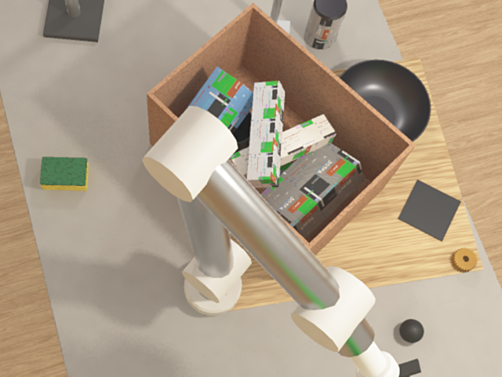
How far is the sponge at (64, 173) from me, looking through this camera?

Maybe 152 centimeters.

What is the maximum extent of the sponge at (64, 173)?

About 9 centimeters, I think.

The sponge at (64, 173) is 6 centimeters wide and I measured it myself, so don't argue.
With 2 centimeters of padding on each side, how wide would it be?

Going by the figure you gave, it's 10 centimeters.

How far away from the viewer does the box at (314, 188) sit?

The depth is 138 centimeters.

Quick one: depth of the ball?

It's 137 centimeters away.

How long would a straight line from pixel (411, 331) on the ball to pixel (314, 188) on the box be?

It comes to 29 centimeters.

